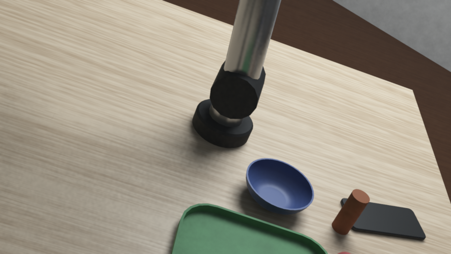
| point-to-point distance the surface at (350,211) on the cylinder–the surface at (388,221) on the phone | 13 cm. |
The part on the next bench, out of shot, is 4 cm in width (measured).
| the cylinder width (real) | 3 cm. |
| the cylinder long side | 9 cm. |
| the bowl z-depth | 105 cm. |
